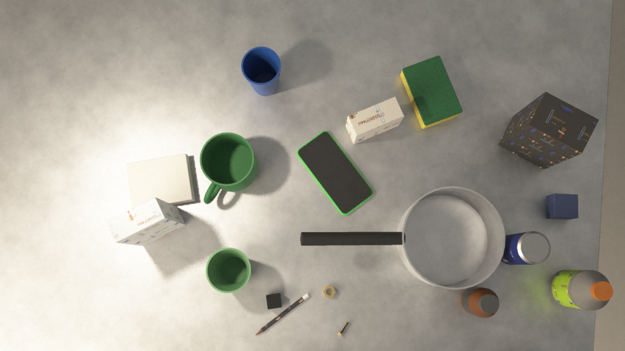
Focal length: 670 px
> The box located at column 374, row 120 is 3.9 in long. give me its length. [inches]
3.9
